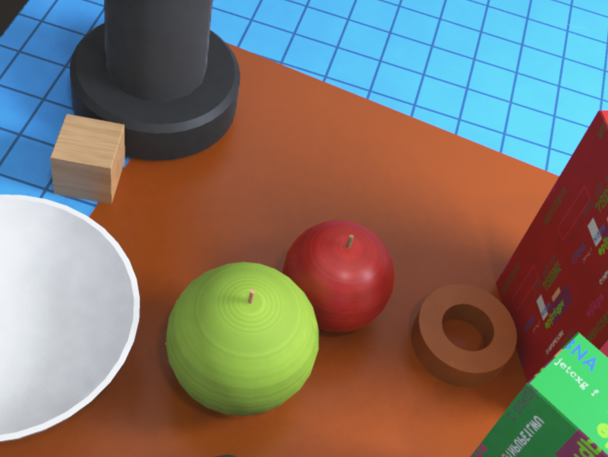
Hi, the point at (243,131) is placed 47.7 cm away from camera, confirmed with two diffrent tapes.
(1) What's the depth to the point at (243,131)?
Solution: 47.7 cm.
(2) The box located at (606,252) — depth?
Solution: 34.4 cm.
